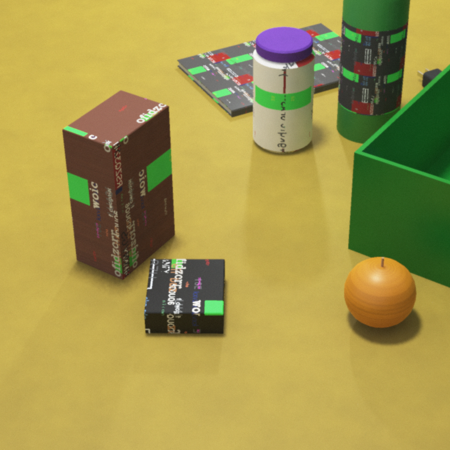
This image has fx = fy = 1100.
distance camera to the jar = 1258mm
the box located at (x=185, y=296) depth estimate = 1055mm
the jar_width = 69mm
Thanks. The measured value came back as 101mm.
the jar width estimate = 101mm
